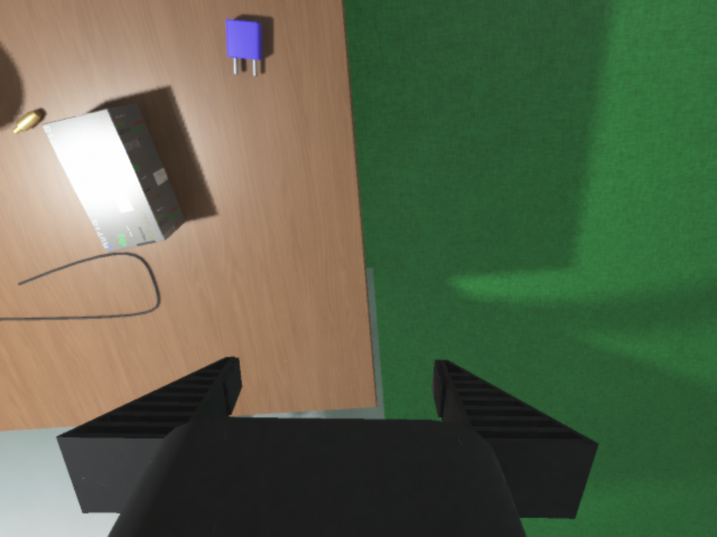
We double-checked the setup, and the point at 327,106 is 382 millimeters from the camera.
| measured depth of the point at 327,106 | 382 millimeters. |
